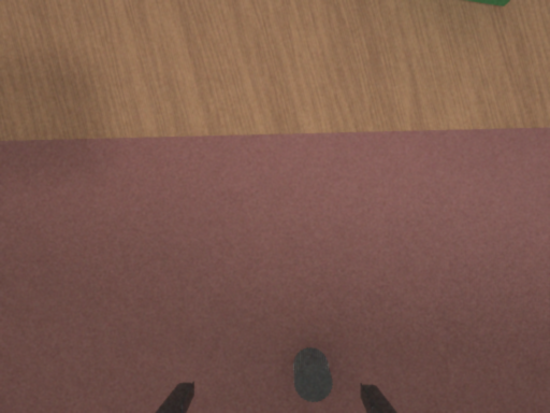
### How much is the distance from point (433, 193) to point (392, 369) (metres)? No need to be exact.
0.09

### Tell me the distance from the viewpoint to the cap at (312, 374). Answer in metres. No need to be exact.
0.15

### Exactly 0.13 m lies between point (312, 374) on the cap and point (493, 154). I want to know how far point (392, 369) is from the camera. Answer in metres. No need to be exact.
0.16

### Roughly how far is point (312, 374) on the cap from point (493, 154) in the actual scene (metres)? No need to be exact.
0.13

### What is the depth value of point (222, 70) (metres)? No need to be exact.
0.16

